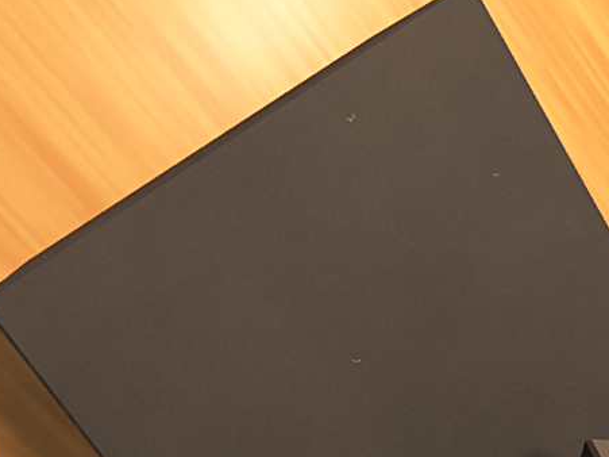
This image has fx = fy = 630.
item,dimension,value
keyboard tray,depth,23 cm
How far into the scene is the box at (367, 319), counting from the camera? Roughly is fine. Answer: 12 cm
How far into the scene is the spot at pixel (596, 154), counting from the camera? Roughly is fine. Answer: 19 cm
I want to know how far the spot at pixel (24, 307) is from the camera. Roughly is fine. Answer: 10 cm
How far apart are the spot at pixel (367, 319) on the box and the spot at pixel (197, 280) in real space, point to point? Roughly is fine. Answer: 3 cm
